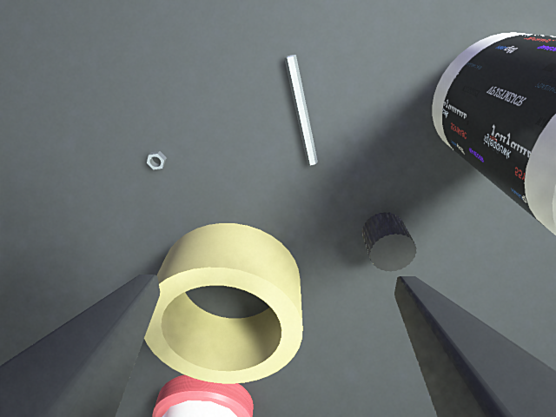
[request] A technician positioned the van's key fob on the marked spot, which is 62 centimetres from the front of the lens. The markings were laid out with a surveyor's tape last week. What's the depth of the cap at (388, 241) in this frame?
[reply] Around 21.9 centimetres.
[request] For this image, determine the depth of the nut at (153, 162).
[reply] Somewhere near 22.4 centimetres.
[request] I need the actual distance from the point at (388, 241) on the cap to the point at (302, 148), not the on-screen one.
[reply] Around 7.7 centimetres.
